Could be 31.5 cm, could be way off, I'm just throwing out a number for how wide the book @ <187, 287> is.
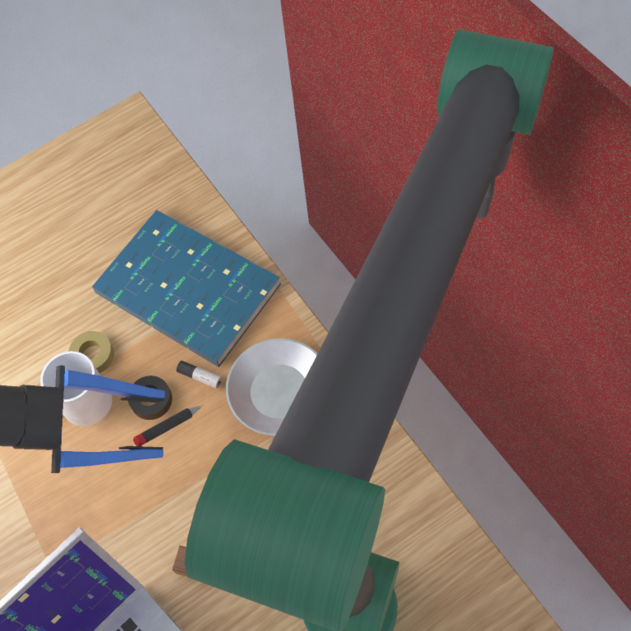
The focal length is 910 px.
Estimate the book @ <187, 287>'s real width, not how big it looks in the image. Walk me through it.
Depth ≈ 135.0 cm
Edge pixels: (159, 330), (213, 241)
Size in the image = sqrt((213 - 159)^2 + (330 - 241)^2) = 104 px
Physical size = depth * size in the image / focal length = 135.0 * 104 / 910 = 15.4 cm
